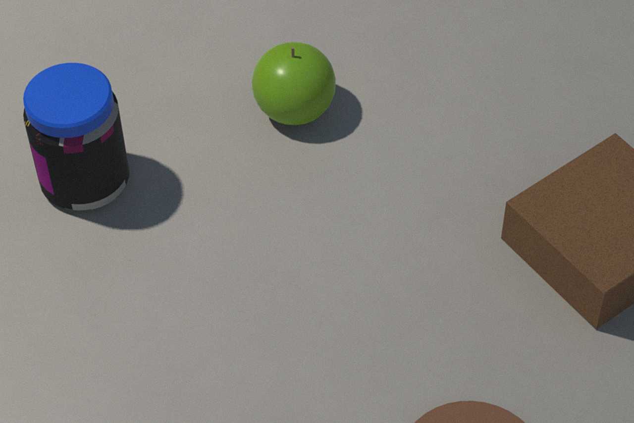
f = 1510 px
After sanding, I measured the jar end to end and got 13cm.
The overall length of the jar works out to 13cm.
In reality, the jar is 8cm wide.
